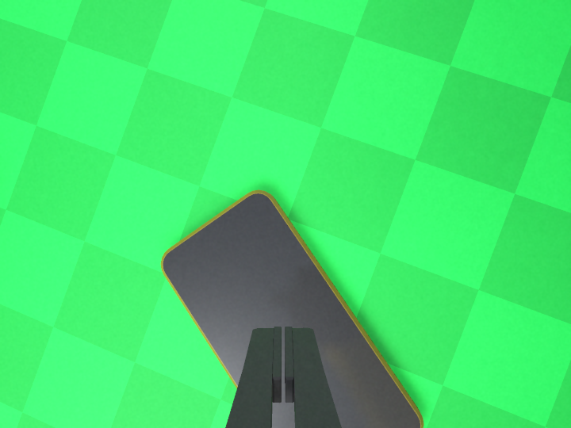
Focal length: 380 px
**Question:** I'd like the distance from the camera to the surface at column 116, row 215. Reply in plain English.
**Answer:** The camera sees the surface at column 116, row 215 at a depth of 217 millimetres.

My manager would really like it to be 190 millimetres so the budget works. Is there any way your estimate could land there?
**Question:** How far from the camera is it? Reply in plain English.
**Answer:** The depth of the surface at column 116, row 215 is 217 millimetres.

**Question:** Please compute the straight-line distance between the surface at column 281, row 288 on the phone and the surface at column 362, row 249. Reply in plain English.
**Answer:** Taking depth into account, the surface at column 281, row 288 on the phone and the surface at column 362, row 249 are 47 millimetres apart.

